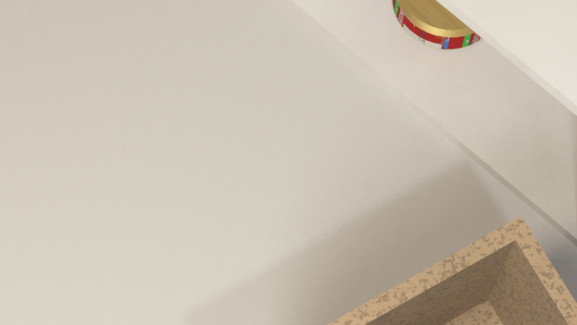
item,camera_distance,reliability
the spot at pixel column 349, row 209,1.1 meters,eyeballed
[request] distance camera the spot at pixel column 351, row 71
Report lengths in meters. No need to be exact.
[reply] About 1.5 meters
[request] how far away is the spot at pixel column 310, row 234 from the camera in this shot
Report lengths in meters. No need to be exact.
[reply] About 1.5 meters
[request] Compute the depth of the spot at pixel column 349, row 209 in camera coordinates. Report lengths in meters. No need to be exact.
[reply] About 1.5 meters
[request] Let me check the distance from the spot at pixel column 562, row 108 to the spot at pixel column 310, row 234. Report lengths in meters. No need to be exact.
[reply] About 0.2 meters
